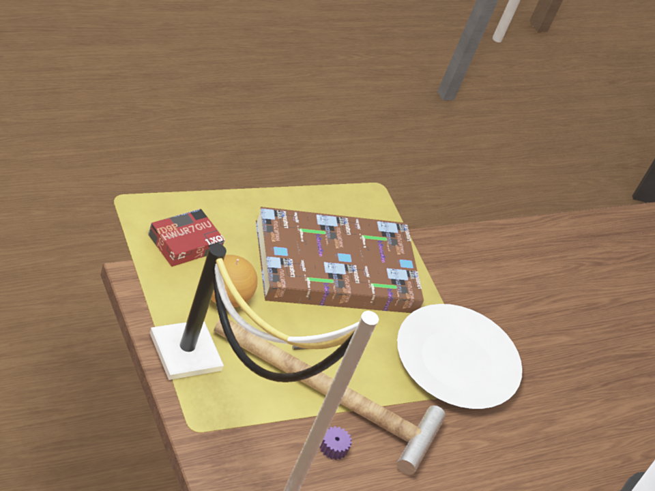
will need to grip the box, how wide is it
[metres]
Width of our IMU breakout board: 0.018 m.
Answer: approx. 0.09 m
